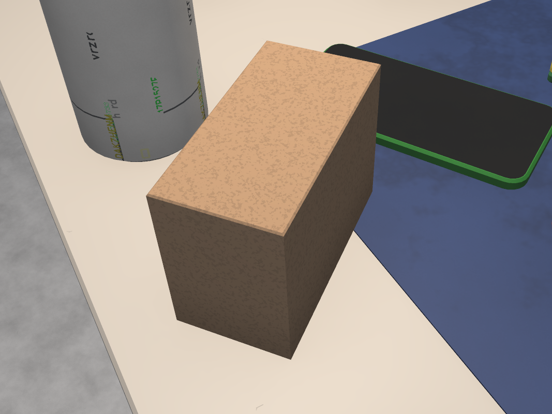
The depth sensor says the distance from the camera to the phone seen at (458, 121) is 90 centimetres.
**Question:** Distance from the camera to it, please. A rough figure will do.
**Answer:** 90 centimetres

